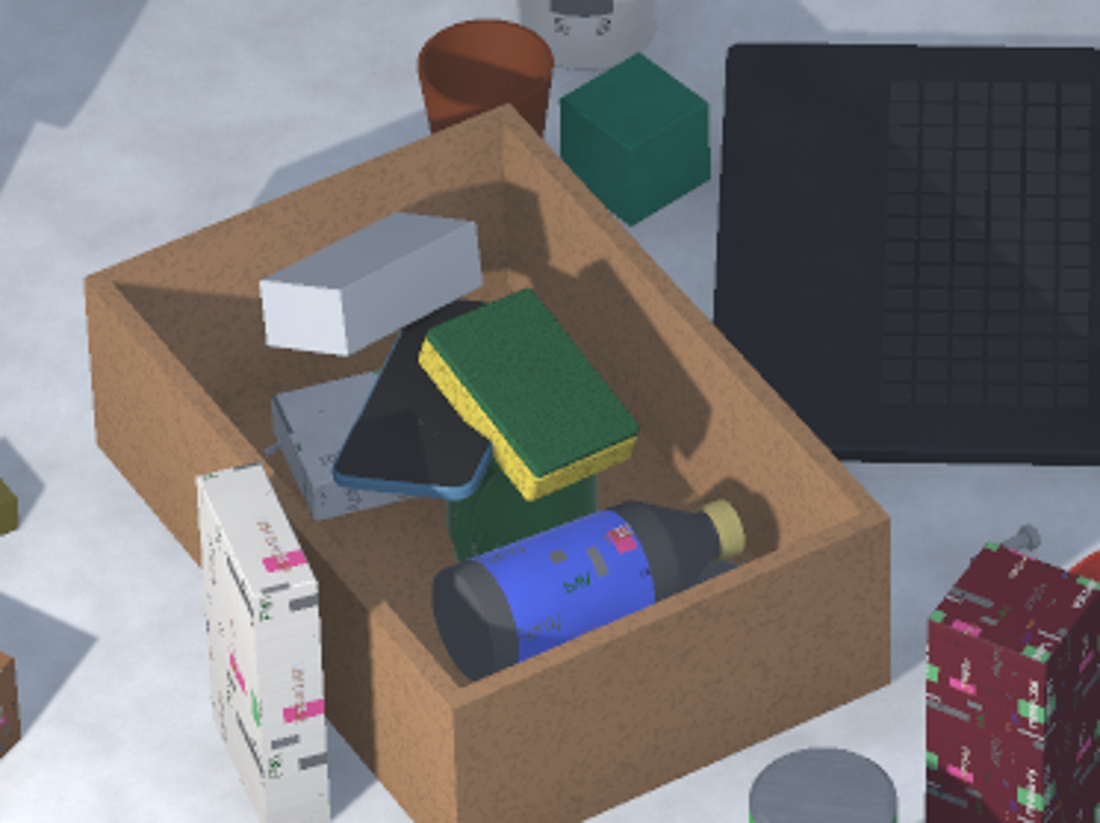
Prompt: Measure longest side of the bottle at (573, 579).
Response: The overall length of the bottle at (573, 579) works out to 17 centimetres.

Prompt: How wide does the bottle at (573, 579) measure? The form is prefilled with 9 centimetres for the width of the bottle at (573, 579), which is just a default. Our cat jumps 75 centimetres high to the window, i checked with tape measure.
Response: The span of the bottle at (573, 579) from edge to edge is 5 centimetres.

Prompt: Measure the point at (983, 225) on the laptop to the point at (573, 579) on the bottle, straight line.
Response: The vector from the point at (983, 225) on the laptop to the point at (573, 579) on the bottle has a length of 42 centimetres.

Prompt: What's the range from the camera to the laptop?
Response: The laptop is at a depth of 501 centimetres.

